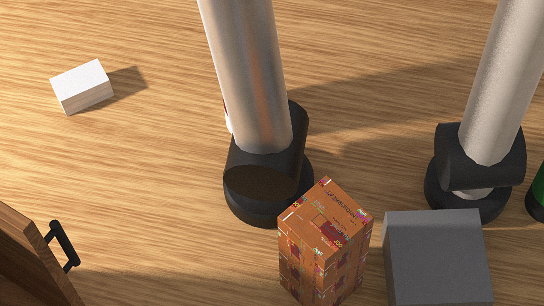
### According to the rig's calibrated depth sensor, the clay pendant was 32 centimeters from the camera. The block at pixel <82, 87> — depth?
116.3 centimeters

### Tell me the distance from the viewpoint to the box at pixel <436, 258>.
99.6 centimeters

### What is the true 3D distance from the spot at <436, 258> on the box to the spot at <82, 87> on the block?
53.2 centimeters

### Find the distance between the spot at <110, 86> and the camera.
118.2 centimeters

